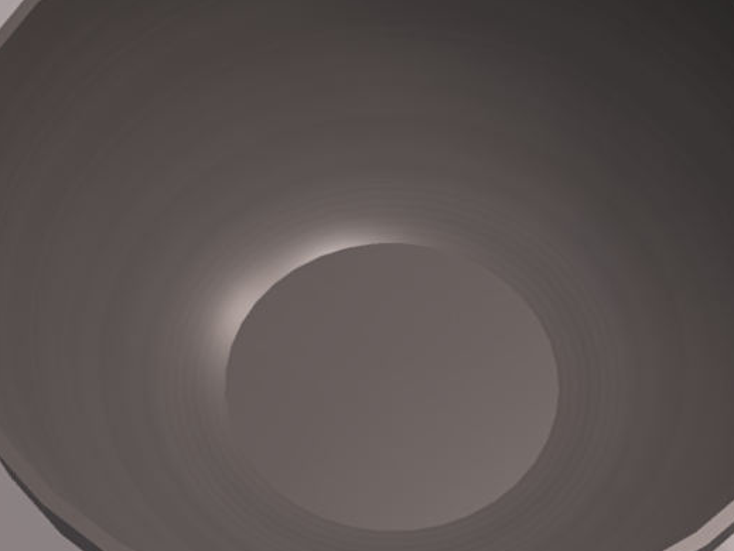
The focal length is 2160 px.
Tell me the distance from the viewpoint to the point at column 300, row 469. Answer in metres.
0.475 m
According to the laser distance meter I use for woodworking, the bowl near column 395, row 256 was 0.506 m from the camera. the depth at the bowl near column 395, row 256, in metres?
0.506 m
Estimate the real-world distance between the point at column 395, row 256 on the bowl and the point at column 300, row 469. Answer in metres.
0.06 m
